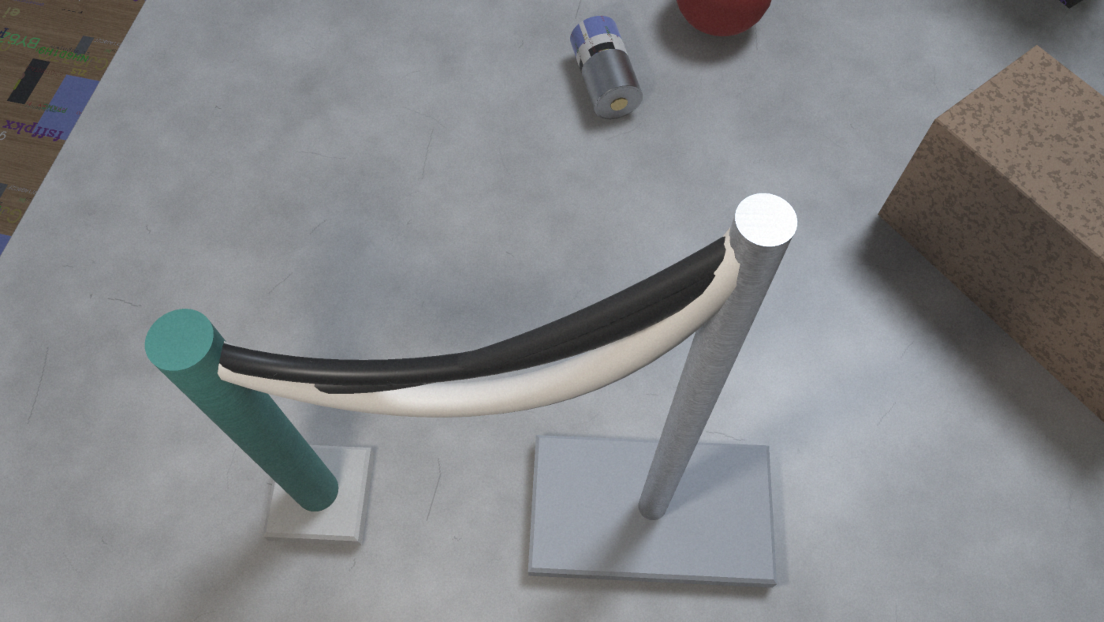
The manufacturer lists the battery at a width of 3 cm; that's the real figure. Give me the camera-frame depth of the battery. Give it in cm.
55

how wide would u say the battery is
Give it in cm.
3

